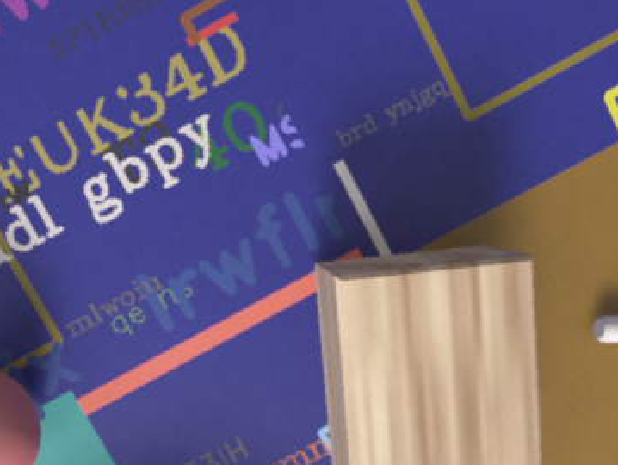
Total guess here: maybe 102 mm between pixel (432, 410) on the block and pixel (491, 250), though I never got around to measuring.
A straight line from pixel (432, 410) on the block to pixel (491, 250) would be 49 mm long.
